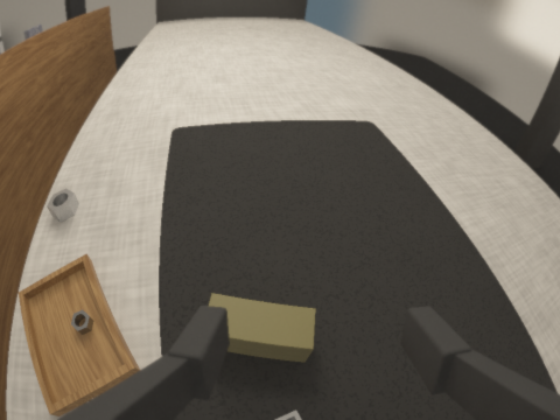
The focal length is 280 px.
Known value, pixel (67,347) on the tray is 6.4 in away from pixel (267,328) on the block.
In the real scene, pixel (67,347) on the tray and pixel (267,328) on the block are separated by 6.4 in, point to point.
